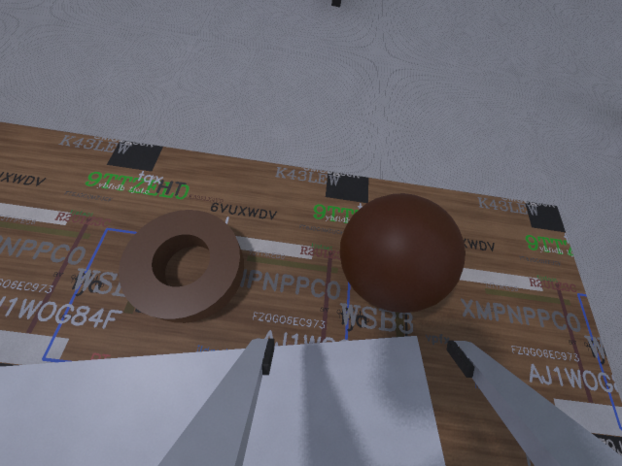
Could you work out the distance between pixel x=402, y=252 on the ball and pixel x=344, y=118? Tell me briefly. About 62.7 inches.
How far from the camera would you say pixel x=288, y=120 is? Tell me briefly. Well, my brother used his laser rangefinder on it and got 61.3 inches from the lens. Depth: 61.3 inches.
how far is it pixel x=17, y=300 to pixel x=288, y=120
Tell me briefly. It comes to 61.4 inches.
